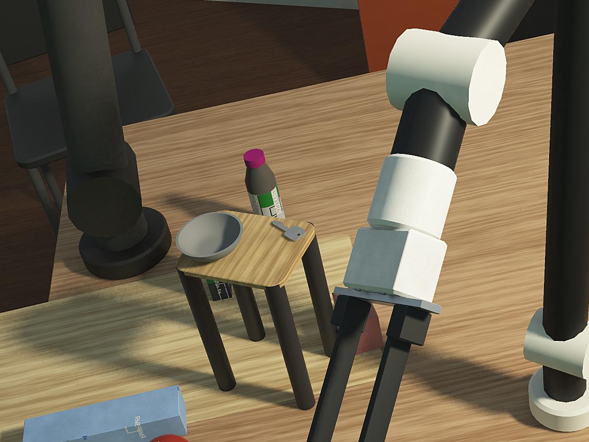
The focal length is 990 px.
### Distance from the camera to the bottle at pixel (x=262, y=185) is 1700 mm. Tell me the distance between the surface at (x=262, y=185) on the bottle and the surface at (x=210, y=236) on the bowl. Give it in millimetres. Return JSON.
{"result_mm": 326}

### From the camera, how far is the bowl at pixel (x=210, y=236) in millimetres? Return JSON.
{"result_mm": 1391}

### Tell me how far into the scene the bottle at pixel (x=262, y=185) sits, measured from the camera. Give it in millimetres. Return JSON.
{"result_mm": 1700}

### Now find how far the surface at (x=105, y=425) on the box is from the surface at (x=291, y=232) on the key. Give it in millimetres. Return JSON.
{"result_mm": 398}

